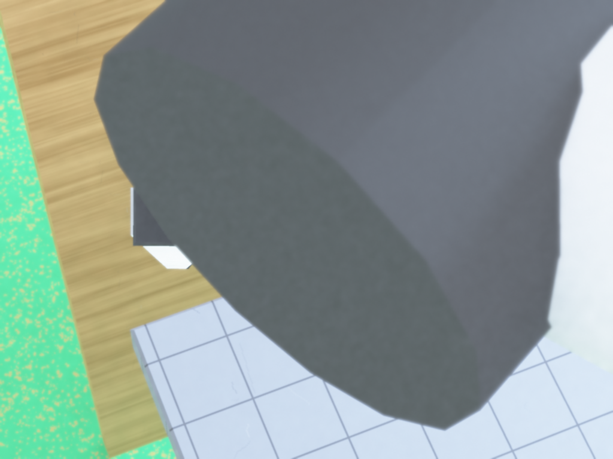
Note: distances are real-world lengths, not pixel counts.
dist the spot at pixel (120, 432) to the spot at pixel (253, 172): 129.2 centimetres
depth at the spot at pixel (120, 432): 151.9 centimetres
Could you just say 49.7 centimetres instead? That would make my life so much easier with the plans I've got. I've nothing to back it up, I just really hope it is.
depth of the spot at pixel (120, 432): 151.9 centimetres
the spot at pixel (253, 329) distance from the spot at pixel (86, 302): 38.3 centimetres
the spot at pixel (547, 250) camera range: 25 centimetres
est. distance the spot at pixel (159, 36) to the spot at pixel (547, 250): 7.2 centimetres
